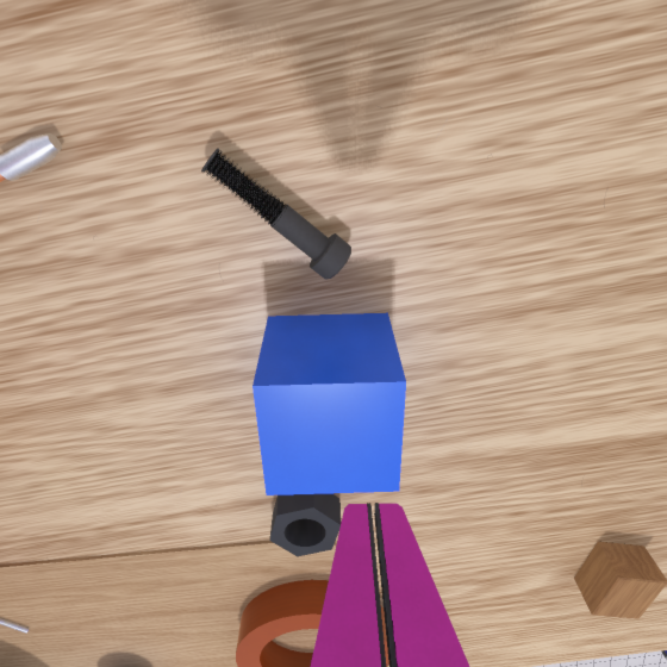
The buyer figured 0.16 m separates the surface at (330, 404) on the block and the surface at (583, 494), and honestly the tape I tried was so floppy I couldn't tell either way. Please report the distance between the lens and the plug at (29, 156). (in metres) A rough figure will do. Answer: 0.19 m
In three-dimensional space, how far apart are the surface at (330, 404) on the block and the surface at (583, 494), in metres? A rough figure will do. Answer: 0.21 m
